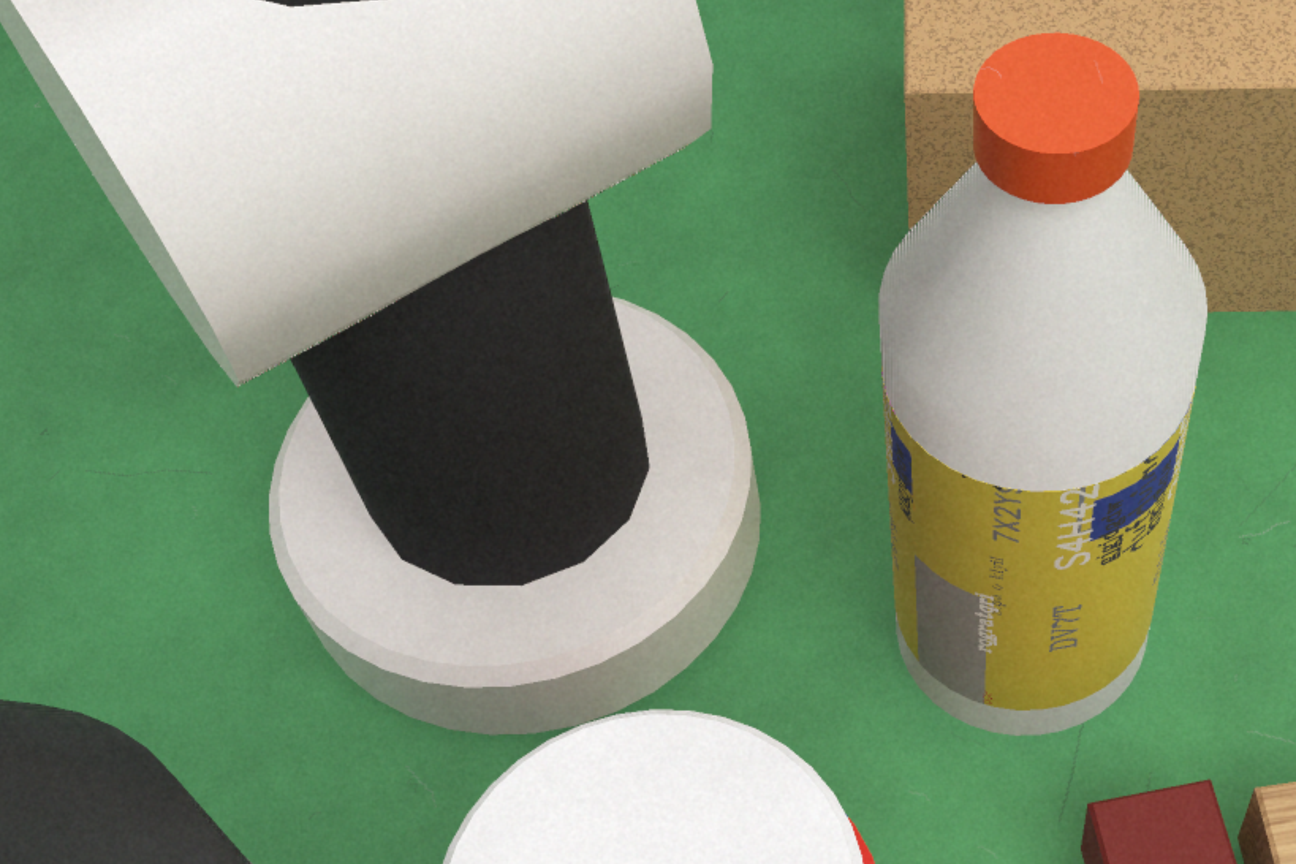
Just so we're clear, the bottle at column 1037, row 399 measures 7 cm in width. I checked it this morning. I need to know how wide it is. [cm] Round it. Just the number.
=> 7
